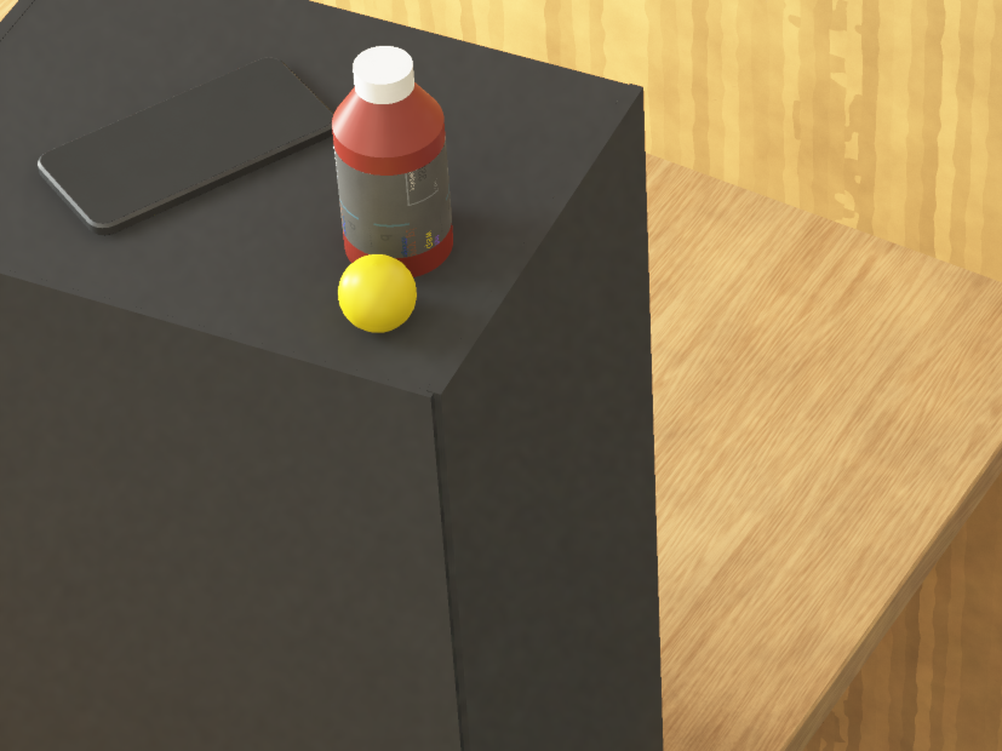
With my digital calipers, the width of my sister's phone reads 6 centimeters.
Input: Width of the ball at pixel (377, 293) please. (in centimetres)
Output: 4
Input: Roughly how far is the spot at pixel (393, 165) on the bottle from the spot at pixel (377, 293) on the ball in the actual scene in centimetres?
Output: 7
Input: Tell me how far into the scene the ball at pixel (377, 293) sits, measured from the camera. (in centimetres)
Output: 202
